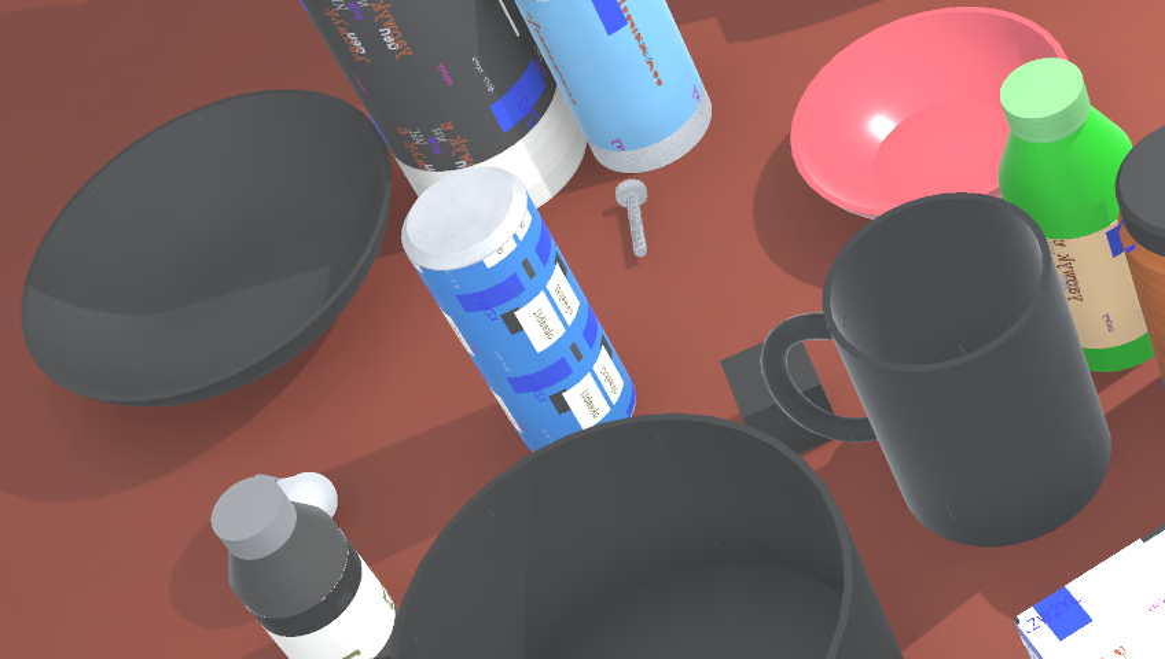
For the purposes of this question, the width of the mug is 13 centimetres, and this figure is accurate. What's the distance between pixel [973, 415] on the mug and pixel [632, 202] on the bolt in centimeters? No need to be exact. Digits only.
27

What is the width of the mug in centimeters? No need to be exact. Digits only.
13

